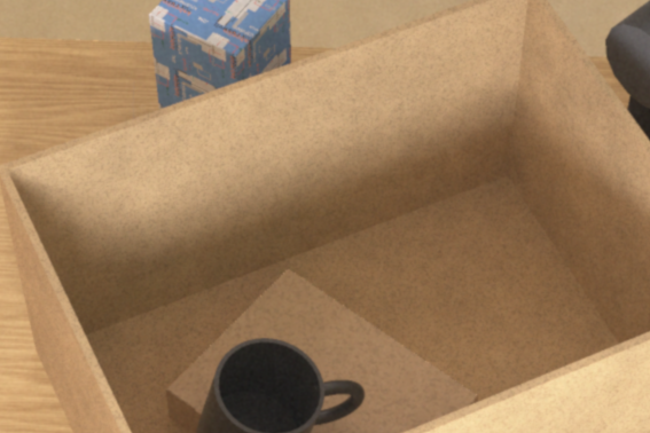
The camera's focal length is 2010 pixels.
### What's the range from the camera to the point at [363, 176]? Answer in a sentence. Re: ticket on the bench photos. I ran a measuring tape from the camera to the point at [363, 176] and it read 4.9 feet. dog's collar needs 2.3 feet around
The point at [363, 176] sits 4.9 feet from the camera.

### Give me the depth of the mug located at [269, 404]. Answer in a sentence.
The camera is separated from the mug located at [269, 404] by 4.6 feet.

